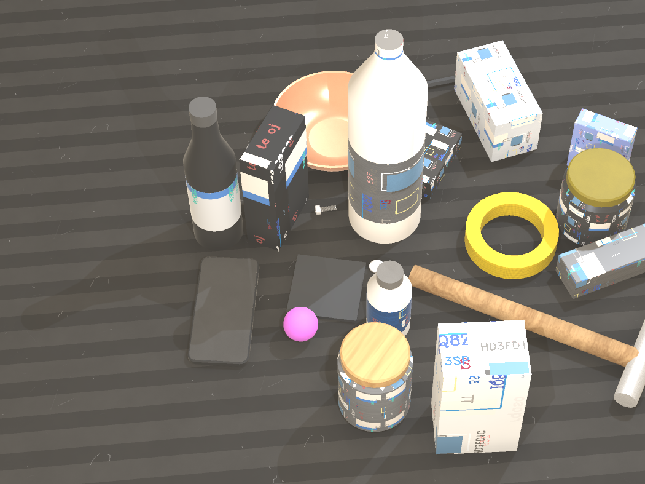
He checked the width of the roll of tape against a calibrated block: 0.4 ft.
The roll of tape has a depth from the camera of 6.3 ft.
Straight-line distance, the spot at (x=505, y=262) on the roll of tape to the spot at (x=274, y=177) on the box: 1.1 ft.
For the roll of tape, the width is 0.4 ft.
